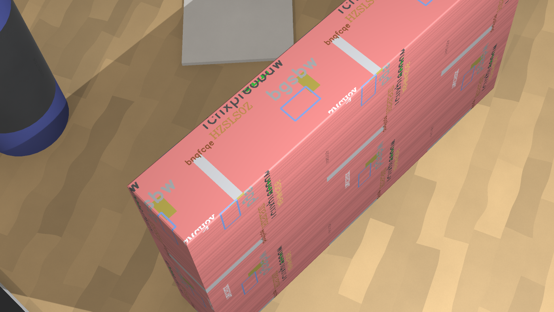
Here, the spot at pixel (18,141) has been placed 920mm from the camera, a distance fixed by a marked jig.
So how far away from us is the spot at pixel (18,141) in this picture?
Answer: The depth at the spot at pixel (18,141) is 920mm.
